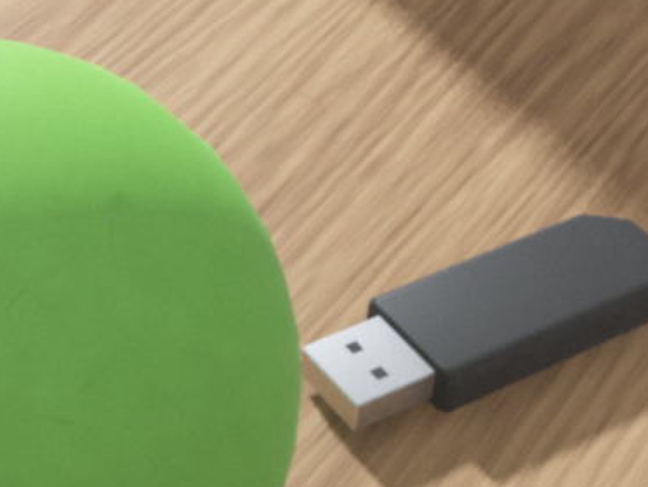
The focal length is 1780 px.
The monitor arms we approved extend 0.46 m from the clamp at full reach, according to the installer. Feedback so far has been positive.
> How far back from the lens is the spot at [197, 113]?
0.267 m.
